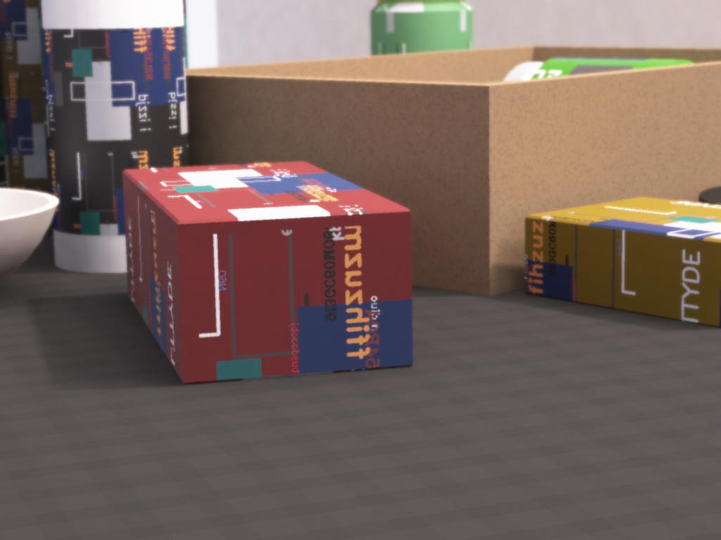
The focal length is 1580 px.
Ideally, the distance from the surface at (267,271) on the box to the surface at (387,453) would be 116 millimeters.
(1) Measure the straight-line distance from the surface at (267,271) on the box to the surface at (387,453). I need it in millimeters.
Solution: around 87 millimeters
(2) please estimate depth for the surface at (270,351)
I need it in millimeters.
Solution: around 450 millimeters
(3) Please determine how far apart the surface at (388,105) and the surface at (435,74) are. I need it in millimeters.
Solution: around 248 millimeters
